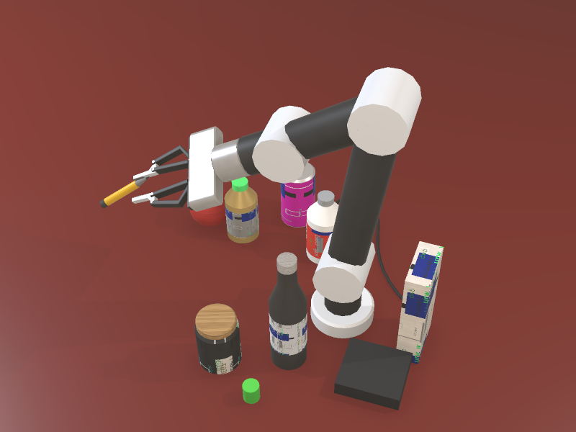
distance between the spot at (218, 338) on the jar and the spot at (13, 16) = 1.35 meters
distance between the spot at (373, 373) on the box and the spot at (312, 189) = 0.39 meters
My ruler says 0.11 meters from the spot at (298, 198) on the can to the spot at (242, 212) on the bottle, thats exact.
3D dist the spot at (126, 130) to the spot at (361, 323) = 0.76 meters
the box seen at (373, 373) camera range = 1.27 meters
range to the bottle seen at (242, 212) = 1.47 meters
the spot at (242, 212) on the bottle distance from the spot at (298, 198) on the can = 0.11 meters
